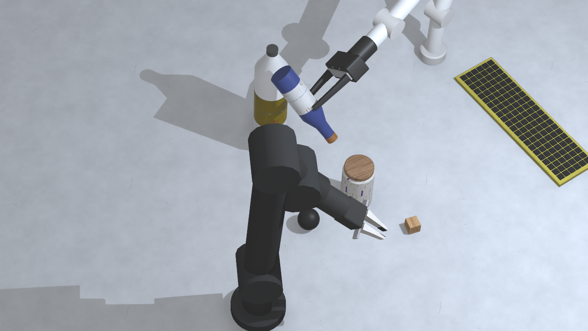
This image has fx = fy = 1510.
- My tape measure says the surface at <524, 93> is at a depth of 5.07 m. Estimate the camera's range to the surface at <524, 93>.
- 5.07 m
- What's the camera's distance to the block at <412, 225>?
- ~4.72 m
